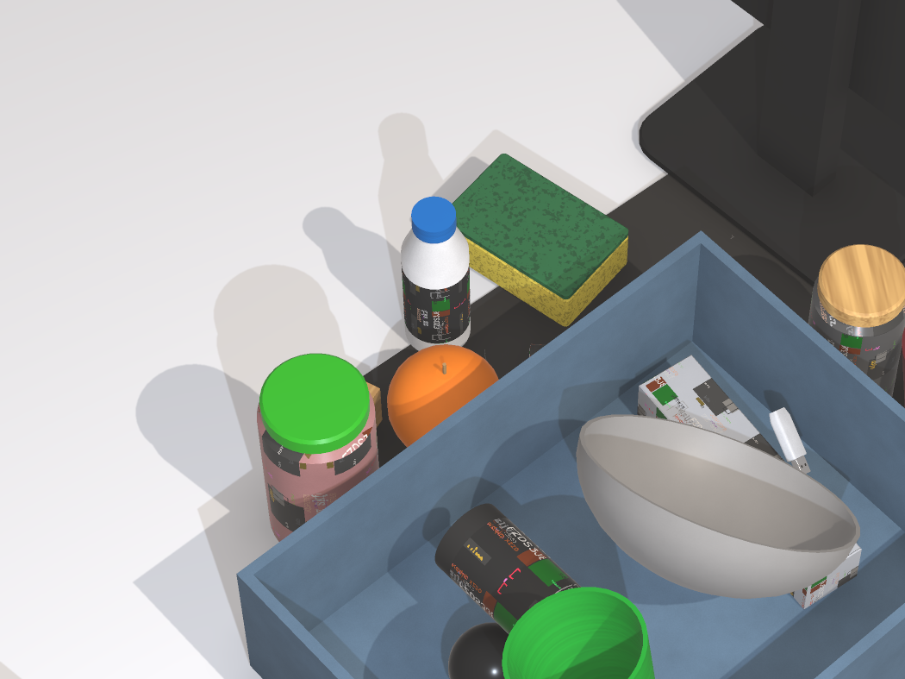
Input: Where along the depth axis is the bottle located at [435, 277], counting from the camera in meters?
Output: 2.04 meters
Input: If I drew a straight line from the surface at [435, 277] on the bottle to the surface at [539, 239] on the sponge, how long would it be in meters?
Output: 0.11 meters
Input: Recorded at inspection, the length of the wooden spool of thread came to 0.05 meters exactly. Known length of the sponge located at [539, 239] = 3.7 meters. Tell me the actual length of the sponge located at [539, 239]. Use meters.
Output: I think there's been a mix-up: it looks like 0.12 meters, not 3.7 meters.
